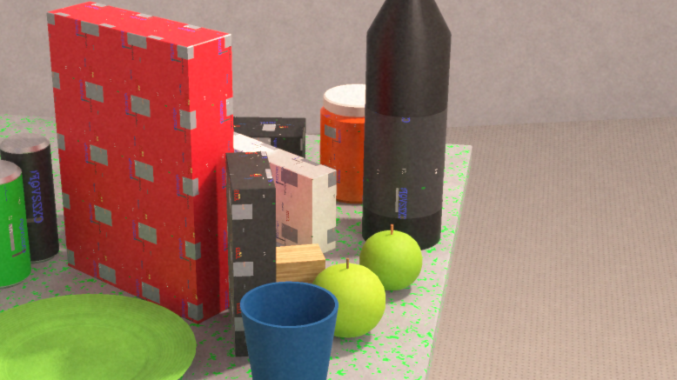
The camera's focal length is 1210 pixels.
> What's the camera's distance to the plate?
approximately 1124mm
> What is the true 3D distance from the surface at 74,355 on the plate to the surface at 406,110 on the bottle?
approximately 425mm
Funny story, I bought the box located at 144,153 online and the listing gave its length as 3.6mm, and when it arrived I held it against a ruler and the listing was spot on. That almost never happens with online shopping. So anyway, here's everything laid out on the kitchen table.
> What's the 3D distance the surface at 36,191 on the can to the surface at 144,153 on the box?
approximately 177mm
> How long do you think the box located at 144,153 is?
About 286mm, going by the photo. Is 3.6mm a typo?
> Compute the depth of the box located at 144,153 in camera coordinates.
approximately 1154mm
